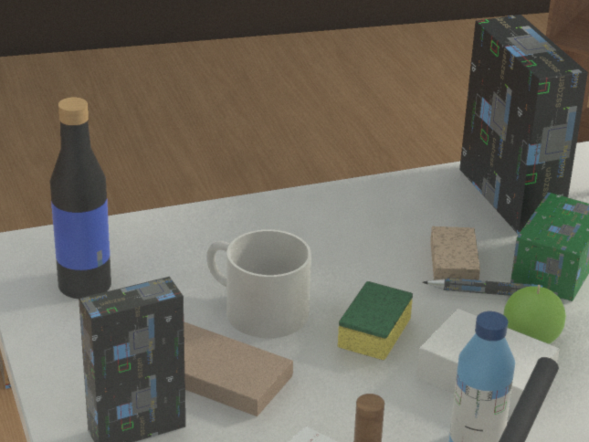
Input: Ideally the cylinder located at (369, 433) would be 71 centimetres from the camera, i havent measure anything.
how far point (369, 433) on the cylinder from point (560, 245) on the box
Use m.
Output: From point (369, 433) on the cylinder to point (560, 245) on the box it is 0.4m.
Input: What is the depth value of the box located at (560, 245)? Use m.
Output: Seen from the camera, the box located at (560, 245) lies at a depth of 1.62m.
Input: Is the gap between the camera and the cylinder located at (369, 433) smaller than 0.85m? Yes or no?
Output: No
